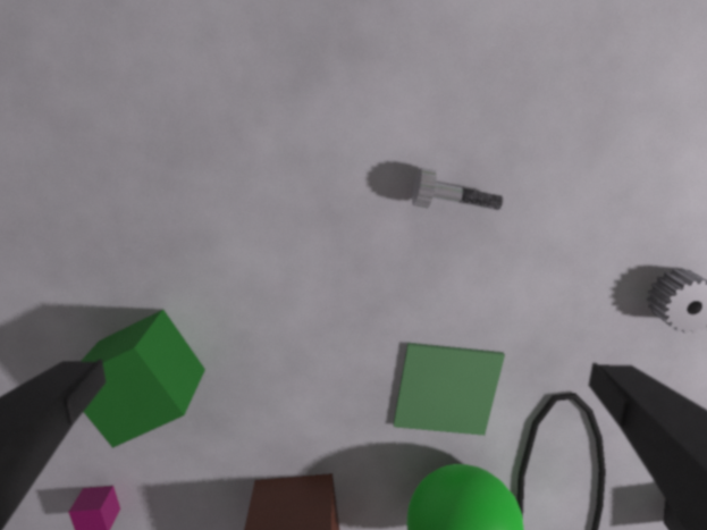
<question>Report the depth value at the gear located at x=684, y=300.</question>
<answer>27.6 cm</answer>
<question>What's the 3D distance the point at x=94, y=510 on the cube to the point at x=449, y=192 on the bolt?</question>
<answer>27.8 cm</answer>
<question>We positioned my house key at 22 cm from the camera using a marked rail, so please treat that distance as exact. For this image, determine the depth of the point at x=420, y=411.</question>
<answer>31.5 cm</answer>
